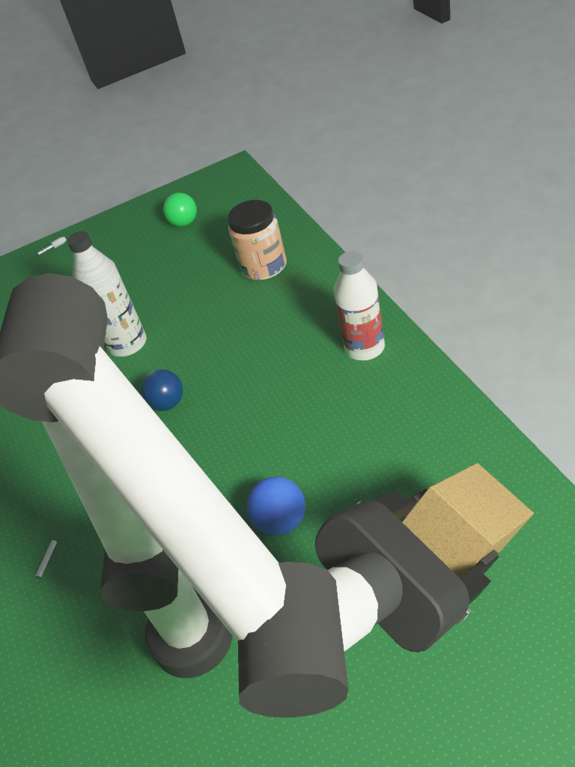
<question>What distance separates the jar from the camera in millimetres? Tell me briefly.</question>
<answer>It's about 1170mm away.</answer>
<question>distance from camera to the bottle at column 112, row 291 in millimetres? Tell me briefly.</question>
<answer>Roughly 1094mm from the viewpoint.</answer>
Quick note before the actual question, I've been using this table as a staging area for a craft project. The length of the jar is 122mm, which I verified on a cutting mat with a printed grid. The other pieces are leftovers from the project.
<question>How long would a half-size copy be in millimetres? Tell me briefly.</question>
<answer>That would be 61mm.</answer>
